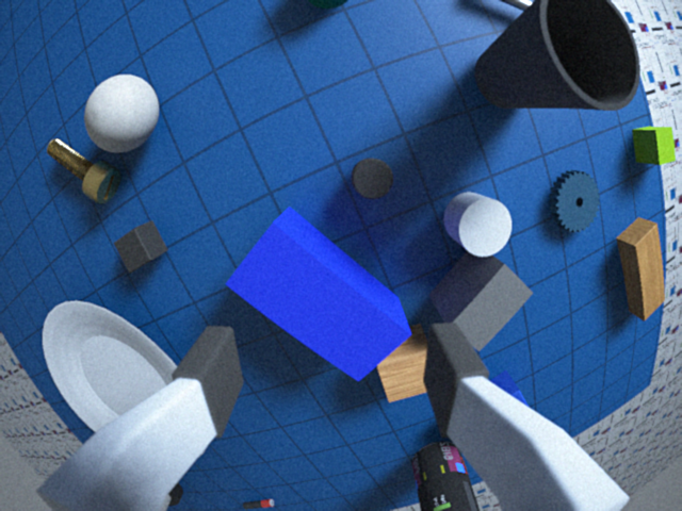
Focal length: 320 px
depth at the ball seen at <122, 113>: 14.9 cm
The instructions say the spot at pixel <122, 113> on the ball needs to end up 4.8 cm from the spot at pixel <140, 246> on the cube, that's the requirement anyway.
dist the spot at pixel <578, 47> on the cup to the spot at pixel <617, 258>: 19.9 cm
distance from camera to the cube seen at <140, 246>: 19.6 cm
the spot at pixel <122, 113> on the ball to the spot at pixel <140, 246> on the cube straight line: 9.2 cm
